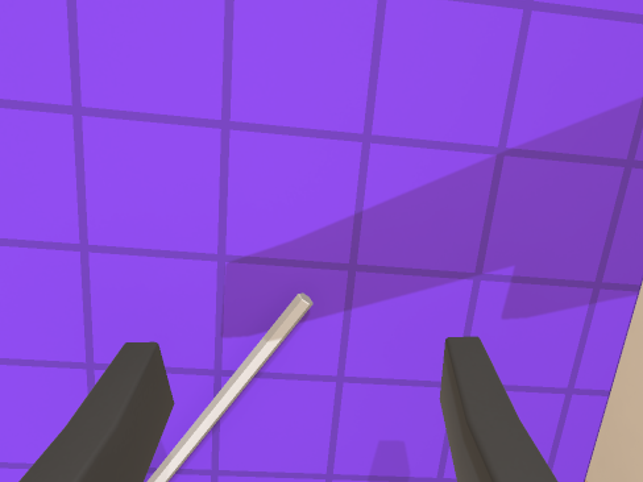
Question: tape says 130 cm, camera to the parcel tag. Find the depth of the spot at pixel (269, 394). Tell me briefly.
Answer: 12.9 cm from the camera.

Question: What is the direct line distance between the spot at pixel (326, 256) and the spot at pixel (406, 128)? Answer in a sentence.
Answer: It comes to 3.5 cm.

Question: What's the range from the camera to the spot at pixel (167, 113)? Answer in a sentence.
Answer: I'd estimate 10.6 cm.

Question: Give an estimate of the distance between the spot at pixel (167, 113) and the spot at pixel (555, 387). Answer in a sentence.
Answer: I get 11.9 cm.

